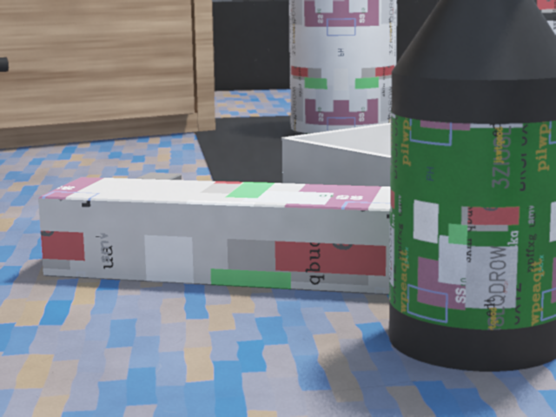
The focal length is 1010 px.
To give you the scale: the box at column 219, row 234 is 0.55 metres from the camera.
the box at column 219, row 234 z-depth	0.55 metres
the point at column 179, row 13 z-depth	1.058 metres
